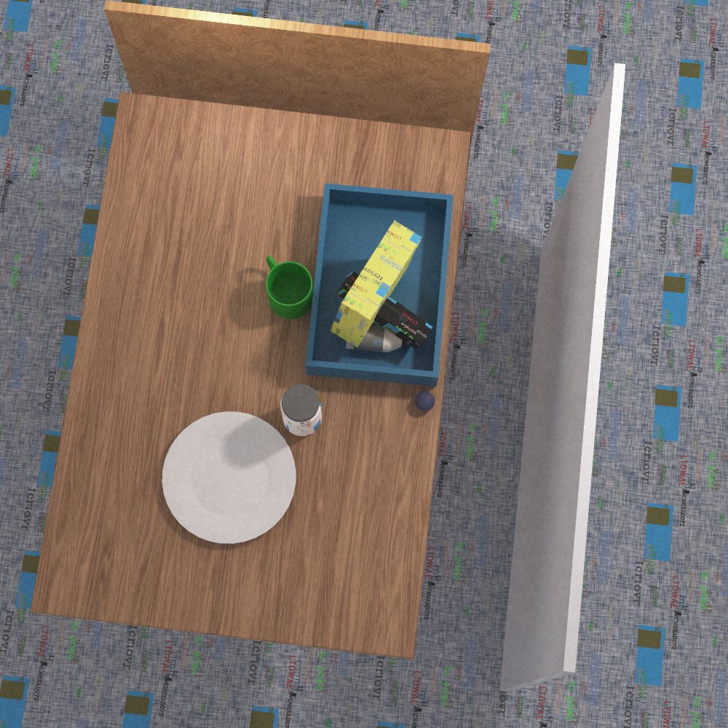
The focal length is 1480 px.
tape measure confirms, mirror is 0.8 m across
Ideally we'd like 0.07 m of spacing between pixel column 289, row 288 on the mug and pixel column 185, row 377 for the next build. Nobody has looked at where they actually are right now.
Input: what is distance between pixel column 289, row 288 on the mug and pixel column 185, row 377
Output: 0.28 m
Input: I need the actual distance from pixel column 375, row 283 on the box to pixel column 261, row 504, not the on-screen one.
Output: 0.49 m
